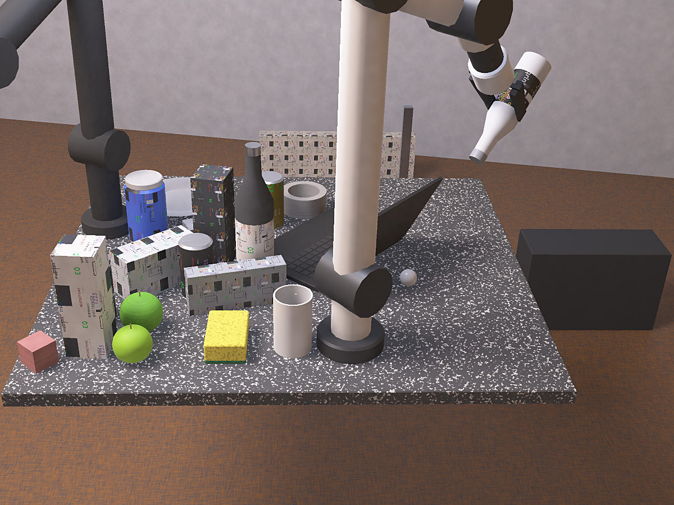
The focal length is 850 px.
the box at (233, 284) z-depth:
1.62 meters.
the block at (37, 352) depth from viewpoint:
1.44 meters.
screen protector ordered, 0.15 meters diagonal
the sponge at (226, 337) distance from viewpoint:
1.5 meters.
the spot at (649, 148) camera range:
4.16 meters.
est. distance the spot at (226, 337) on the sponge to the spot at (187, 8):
3.06 meters.
